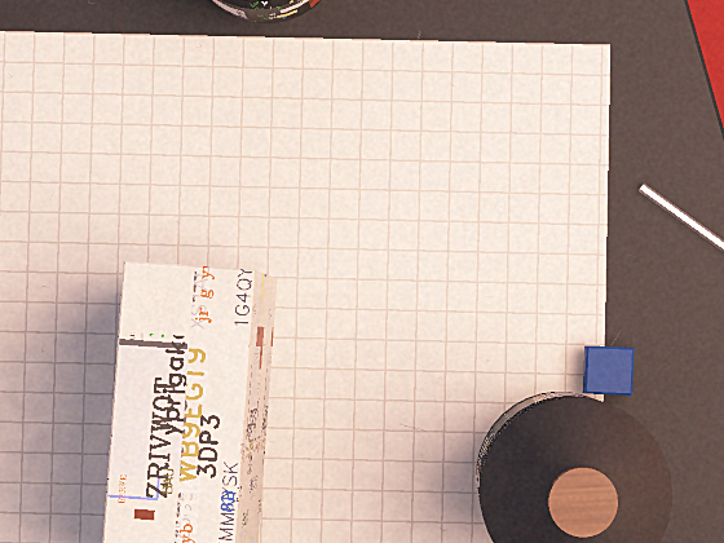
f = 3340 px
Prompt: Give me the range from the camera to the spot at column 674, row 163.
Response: Approximately 5.8 ft.

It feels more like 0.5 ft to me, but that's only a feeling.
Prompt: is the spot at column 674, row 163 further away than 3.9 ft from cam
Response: Yes.

